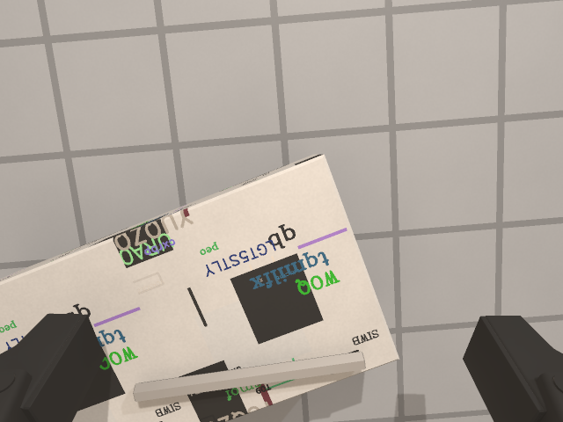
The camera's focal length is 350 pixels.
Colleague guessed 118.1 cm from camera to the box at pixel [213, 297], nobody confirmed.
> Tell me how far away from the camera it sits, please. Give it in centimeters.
9.9
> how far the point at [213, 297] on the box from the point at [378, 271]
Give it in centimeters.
6.5
